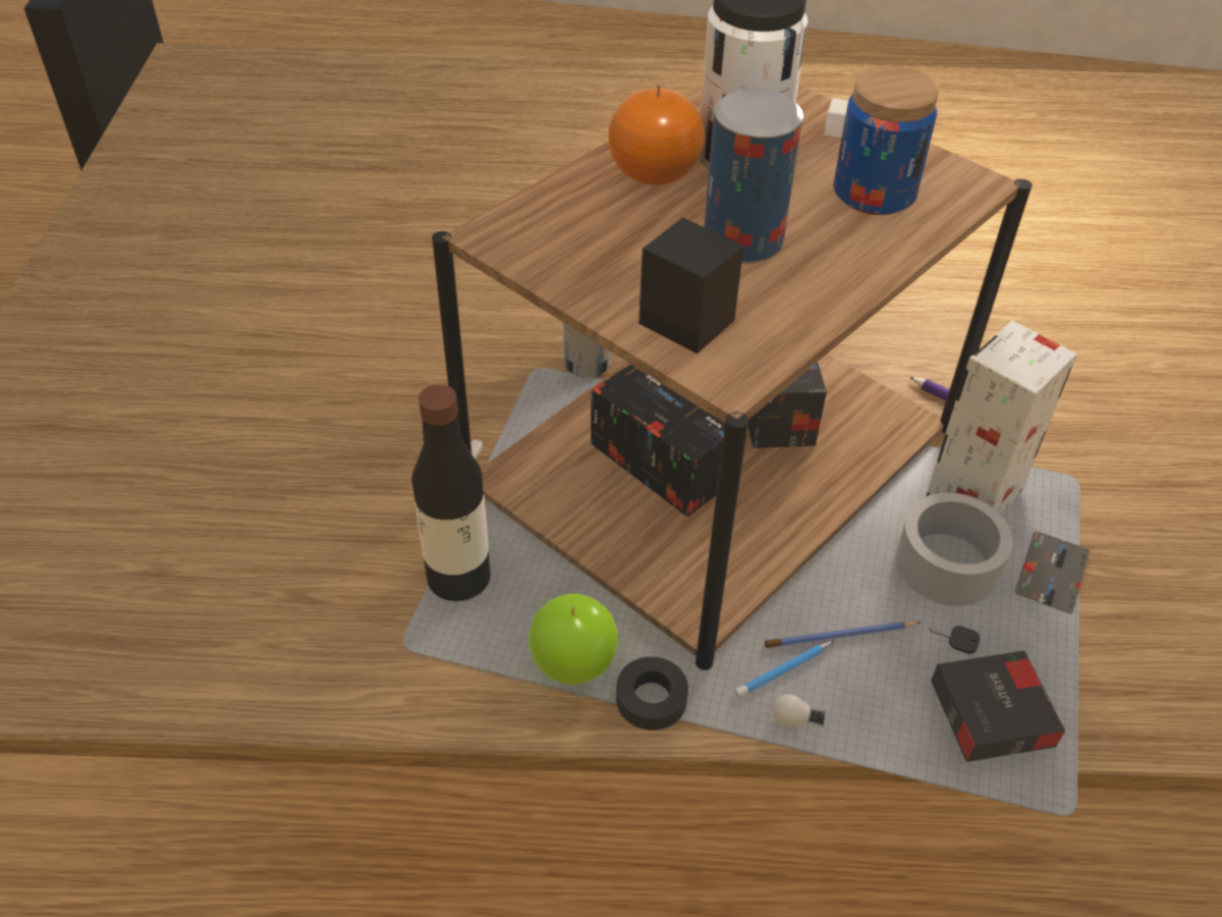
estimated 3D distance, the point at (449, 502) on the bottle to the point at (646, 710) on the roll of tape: 24 centimeters
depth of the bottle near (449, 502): 99.5 centimeters
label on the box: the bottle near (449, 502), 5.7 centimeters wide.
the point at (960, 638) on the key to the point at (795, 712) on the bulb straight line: 18.7 centimeters
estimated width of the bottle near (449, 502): 5.7 centimeters
